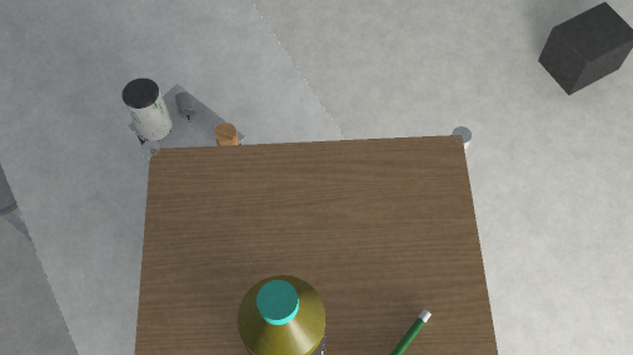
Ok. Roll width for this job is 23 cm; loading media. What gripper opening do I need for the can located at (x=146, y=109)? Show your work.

Distance from the camera ≈ 121.3 cm
Endpoints: (131, 116), (164, 102)
Size in pixels = √((164 - 131)² + (116 - 102)²) = 36 px
Focal length ≈ 670 px
True size = distance from the camera × size in pixels / focal length = 121.3 × 36 / 670 = 6.5 cm
